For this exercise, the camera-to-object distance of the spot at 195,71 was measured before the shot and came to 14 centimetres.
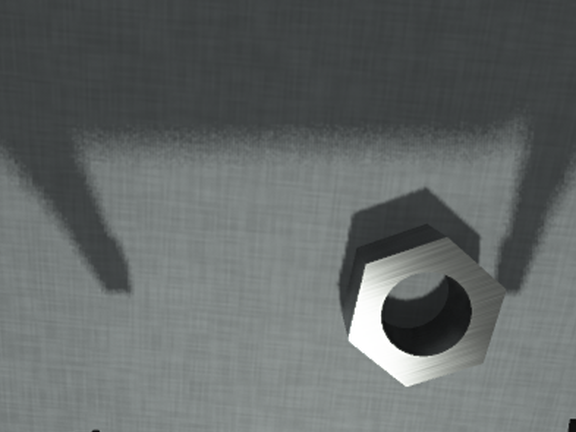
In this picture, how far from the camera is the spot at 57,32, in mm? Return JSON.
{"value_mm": 139}

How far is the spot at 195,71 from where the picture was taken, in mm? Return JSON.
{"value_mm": 140}

